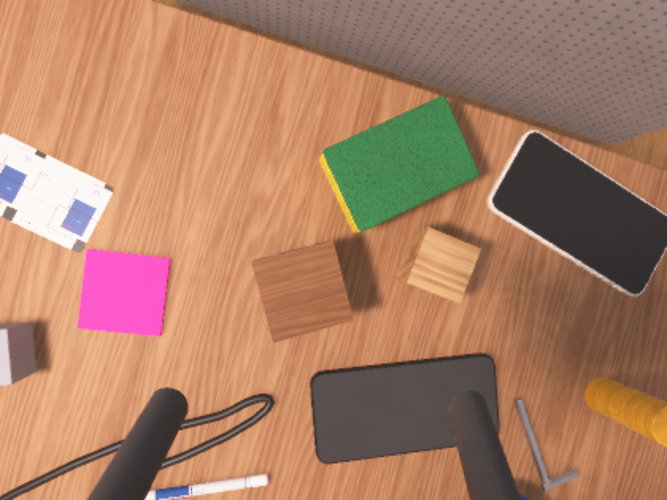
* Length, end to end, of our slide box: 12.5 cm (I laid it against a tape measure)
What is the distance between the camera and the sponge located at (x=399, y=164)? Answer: 38.3 cm from the camera.
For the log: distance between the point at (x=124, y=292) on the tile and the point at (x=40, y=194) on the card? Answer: The distance is about 9.2 cm.
